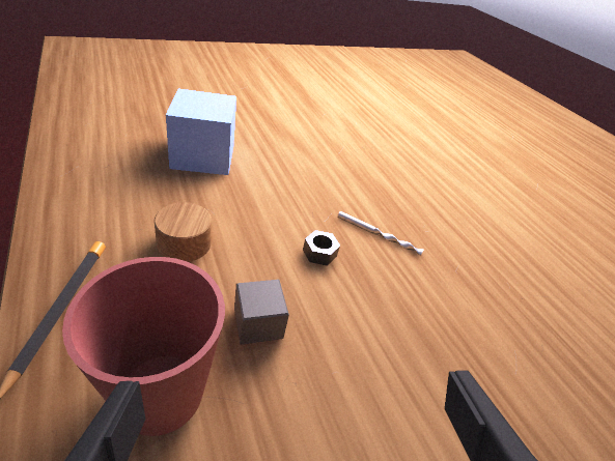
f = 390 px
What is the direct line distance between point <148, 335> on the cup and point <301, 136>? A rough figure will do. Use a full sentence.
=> Between point <148, 335> on the cup and point <301, 136>, the distance is 0.32 m.
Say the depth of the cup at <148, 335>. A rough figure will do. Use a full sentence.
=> The depth at the cup at <148, 335> is 0.23 m.
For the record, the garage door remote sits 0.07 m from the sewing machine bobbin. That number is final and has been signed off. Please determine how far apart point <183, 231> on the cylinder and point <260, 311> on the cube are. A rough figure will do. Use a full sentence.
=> A string stretched from point <183, 231> on the cylinder to point <260, 311> on the cube would measure 0.09 m.
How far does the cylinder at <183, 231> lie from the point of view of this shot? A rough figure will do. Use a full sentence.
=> The cylinder at <183, 231> sits 0.29 m from the camera.
